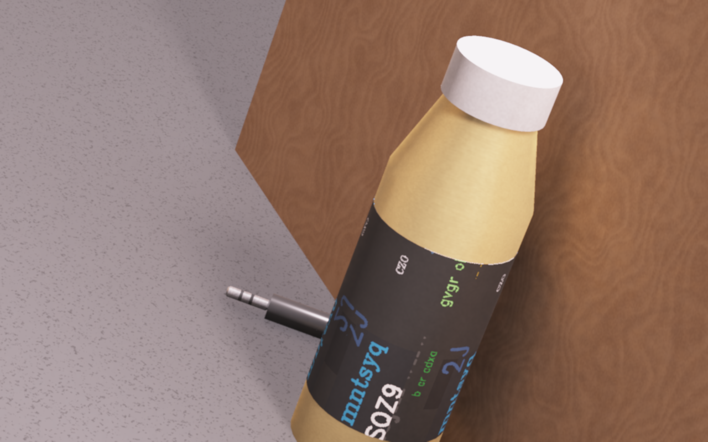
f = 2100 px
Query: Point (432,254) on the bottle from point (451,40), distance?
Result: 10.1 centimeters
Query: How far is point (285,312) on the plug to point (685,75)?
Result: 17.4 centimeters
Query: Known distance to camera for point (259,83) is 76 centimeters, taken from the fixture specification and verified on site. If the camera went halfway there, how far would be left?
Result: 38 centimeters
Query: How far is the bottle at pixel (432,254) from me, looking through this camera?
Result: 56.4 centimeters
